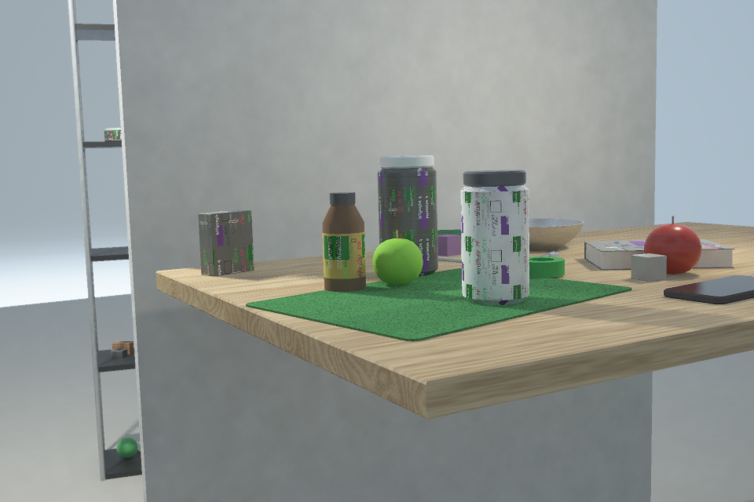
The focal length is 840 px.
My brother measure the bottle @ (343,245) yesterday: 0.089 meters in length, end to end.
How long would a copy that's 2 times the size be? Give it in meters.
0.178
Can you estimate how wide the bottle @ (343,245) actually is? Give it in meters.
0.038
